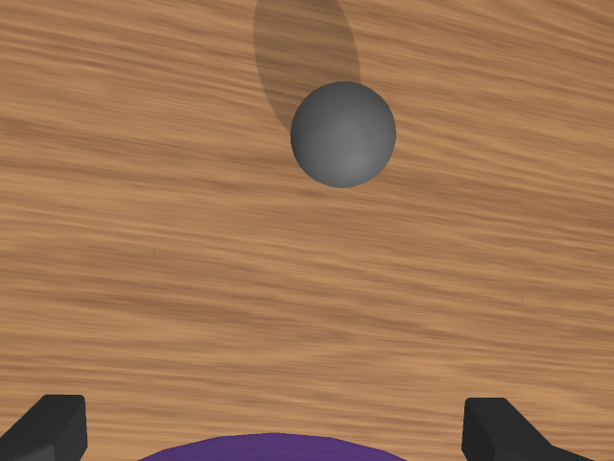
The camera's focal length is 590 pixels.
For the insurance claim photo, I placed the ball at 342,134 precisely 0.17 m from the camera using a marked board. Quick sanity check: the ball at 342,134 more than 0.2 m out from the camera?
no
